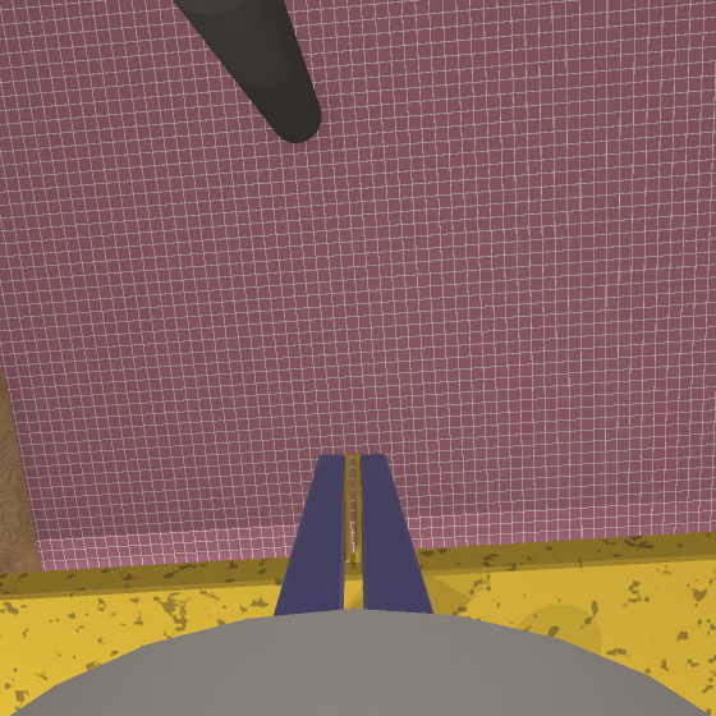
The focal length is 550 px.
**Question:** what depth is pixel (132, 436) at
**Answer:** 1071 mm

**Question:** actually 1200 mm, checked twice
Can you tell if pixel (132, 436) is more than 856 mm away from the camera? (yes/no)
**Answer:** yes

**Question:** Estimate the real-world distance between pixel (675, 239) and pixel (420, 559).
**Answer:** 1016 mm

